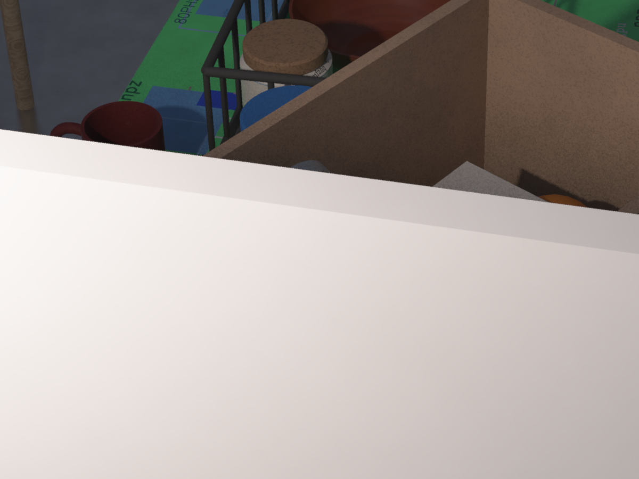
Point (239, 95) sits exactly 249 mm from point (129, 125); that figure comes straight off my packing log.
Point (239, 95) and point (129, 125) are 249 mm apart.
